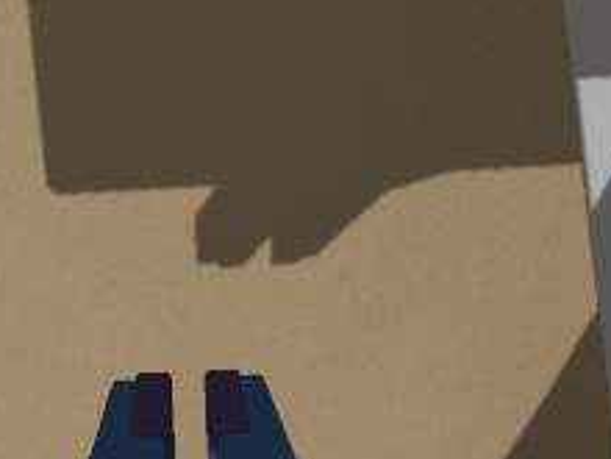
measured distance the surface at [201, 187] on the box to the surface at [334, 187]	3.1 centimeters
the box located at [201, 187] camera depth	13.3 centimeters
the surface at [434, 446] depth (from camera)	17 centimeters
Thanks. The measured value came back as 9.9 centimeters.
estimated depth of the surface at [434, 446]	9.9 centimeters
